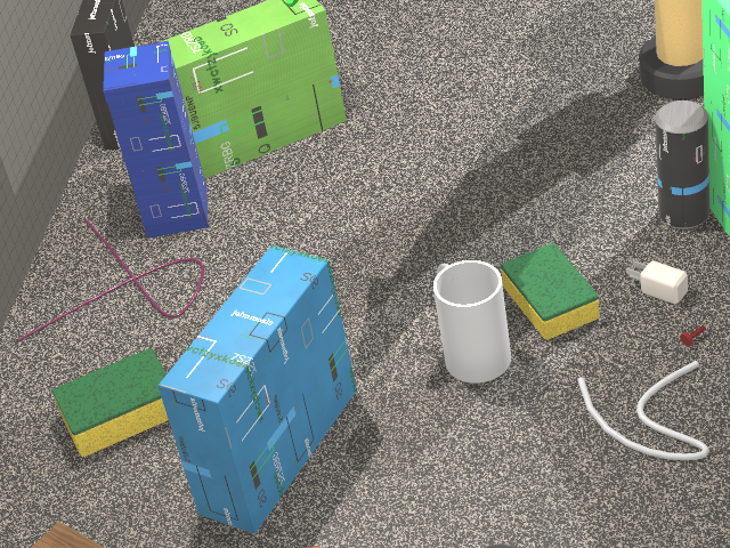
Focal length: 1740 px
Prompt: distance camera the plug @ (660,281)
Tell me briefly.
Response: Estimated at 1.73m.

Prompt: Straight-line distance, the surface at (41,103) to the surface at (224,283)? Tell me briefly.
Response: approx 0.55m

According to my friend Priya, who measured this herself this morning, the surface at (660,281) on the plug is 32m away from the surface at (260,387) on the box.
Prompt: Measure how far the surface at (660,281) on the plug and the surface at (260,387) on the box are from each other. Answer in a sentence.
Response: 32m can't be right. It looks like about 0.44m.

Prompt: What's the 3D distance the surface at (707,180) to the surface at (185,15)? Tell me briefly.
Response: About 0.8m apart.

